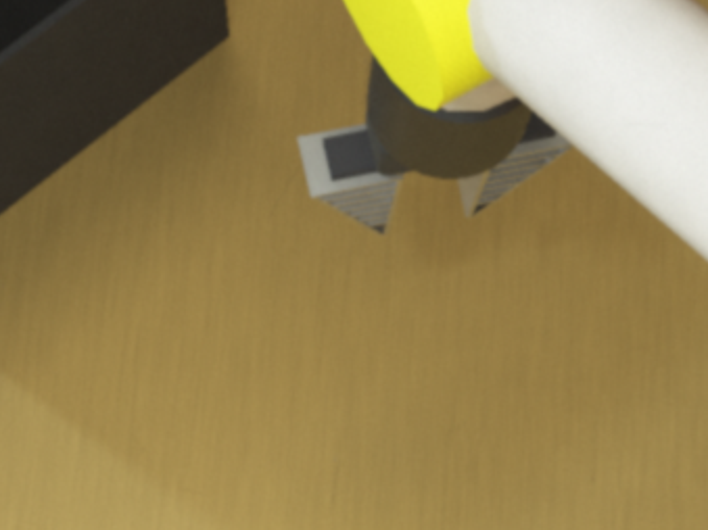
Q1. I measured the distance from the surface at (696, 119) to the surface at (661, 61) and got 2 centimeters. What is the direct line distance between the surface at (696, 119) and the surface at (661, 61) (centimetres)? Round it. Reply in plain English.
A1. Measured point to point, the surface at (696, 119) and the surface at (661, 61) are 2 centimeters apart.

